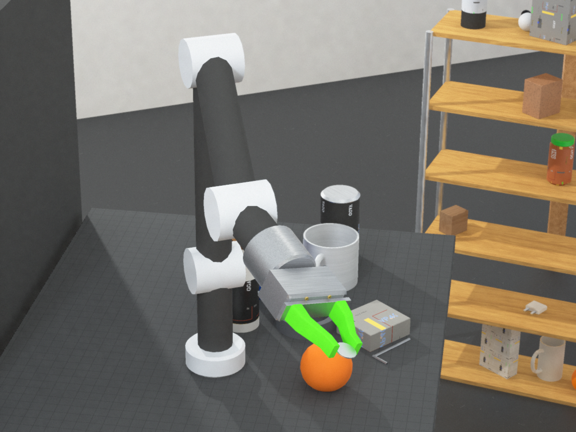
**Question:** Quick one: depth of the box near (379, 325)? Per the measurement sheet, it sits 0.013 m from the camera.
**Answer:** I think there's been a mix-up: it looks like 2.33 m, not 0.013 m.

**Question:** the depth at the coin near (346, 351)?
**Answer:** 1.73 m

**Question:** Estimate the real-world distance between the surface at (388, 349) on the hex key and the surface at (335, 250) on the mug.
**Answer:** 0.21 m

